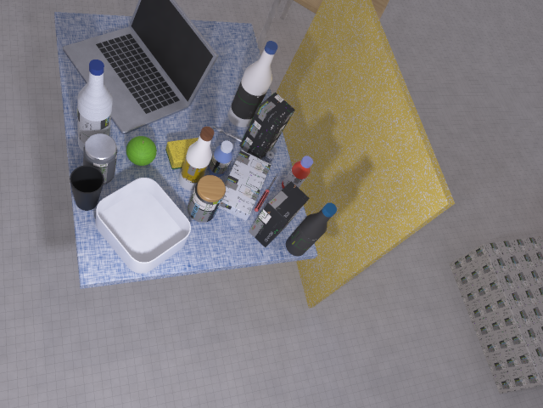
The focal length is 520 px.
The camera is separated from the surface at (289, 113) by 1346 mm.
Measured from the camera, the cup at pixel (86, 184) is 1250 mm away.
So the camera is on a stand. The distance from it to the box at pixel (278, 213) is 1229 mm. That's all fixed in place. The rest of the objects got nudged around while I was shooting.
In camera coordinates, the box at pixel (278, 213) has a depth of 1229 mm.
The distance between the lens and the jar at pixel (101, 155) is 1199 mm.
